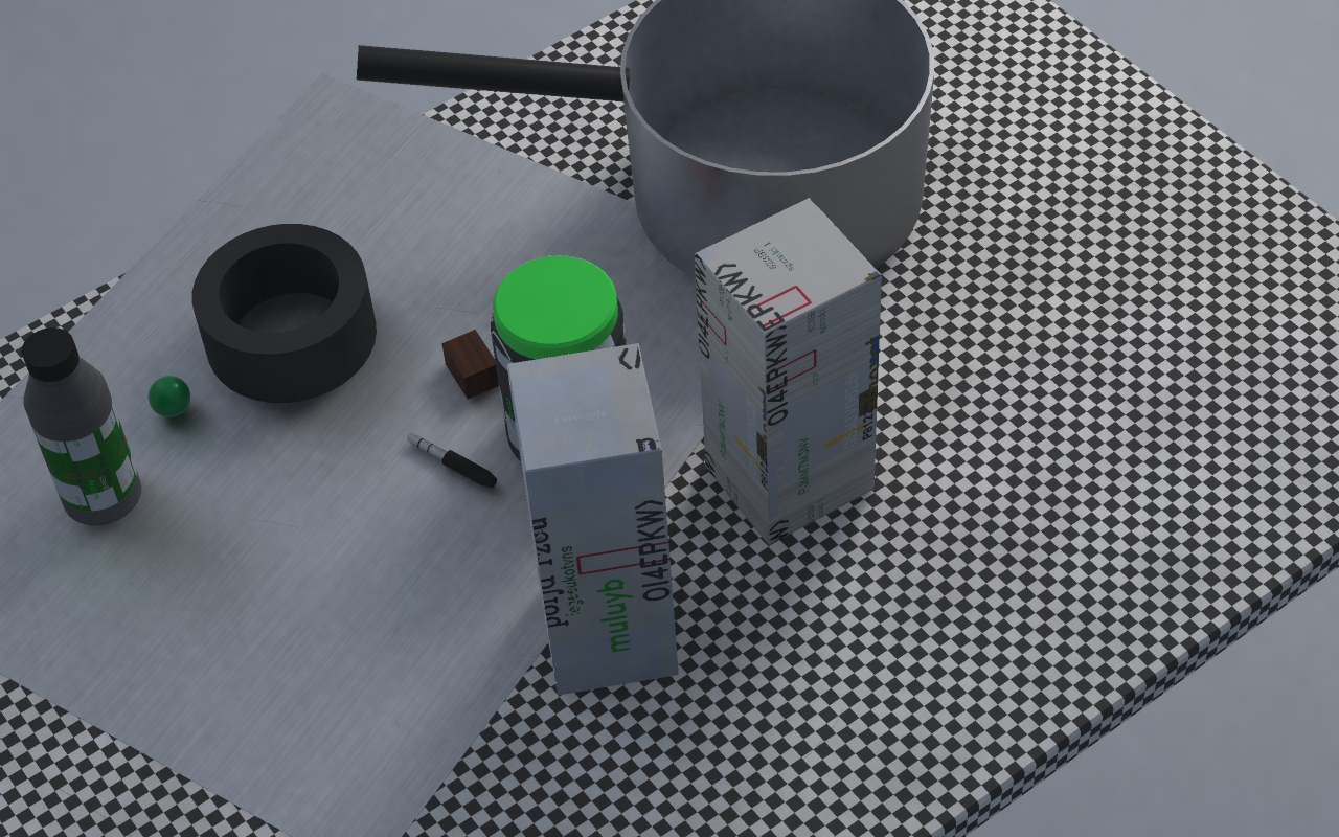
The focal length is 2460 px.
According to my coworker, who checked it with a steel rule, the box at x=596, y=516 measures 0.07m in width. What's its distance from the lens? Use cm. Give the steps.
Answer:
Real size = 7.0 cm (from the question)
Opposite edges: (531, 528), (665, 509)
Size in pixels = √((665 - 531)² + (528 - 509)²) = 135 px
Depth = focal length · real size / size in pixels = 2460 · 7.0 / 135 = 127.6 cm
